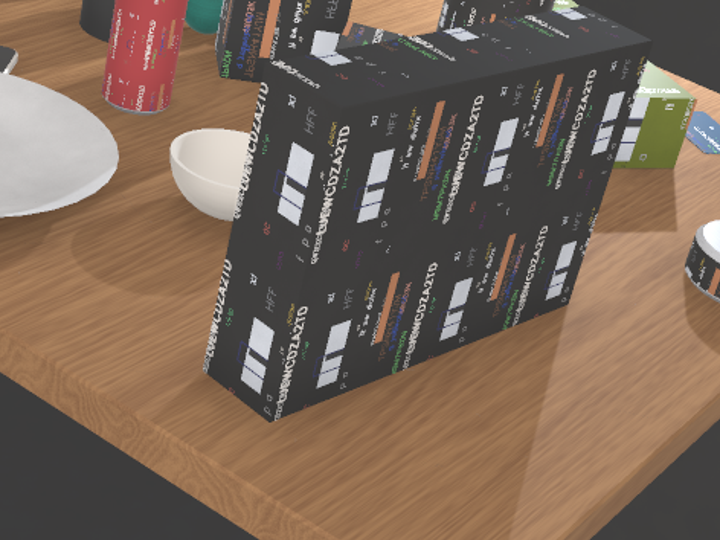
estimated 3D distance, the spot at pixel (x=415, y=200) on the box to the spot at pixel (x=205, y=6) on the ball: 52.2cm
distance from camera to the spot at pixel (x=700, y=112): 150.6cm
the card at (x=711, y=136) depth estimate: 145.8cm
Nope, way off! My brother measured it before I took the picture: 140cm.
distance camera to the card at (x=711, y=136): 140cm
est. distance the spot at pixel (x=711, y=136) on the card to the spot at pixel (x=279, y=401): 65cm
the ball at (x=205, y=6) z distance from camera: 132.5cm
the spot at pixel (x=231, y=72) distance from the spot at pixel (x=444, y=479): 50.7cm
